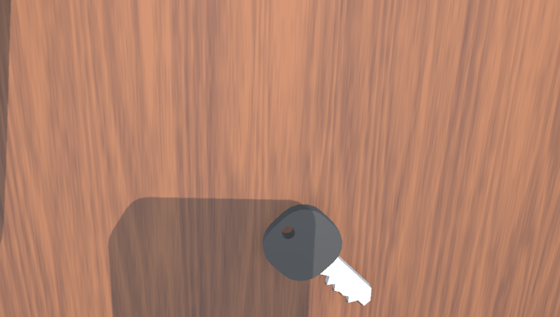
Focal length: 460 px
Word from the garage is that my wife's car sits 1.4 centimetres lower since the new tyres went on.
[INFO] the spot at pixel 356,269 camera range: 14 centimetres
